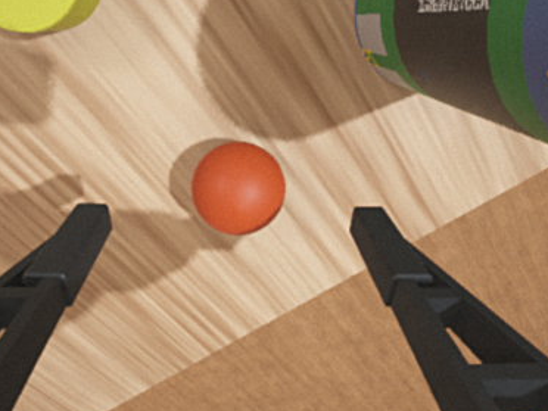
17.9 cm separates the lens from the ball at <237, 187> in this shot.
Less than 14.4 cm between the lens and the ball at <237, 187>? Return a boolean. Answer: False
